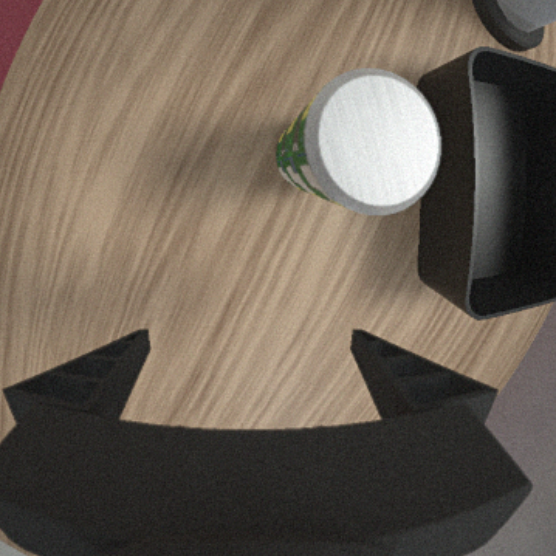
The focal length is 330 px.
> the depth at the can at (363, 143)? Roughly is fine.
About 10 cm.
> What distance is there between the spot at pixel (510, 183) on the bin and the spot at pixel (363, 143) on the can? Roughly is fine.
About 24 cm.
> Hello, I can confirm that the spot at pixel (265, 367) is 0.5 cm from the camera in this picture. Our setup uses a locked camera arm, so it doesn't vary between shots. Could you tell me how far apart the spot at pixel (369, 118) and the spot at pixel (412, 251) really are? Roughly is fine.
About 18 cm.
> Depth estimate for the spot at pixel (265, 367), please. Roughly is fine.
It looks closer to 28 cm, so I'd double-check that 0.5 cm.
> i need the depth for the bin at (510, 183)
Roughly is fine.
About 24 cm.
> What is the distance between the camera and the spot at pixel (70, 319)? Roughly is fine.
About 25 cm.
